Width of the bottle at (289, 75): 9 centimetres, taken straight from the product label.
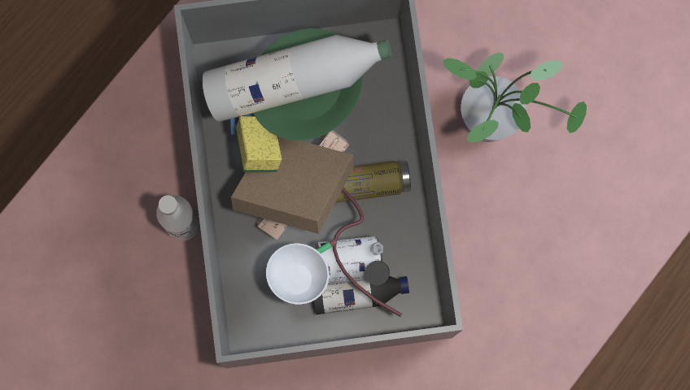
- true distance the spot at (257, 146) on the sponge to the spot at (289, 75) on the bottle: 14 centimetres
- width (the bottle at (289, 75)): 9 centimetres
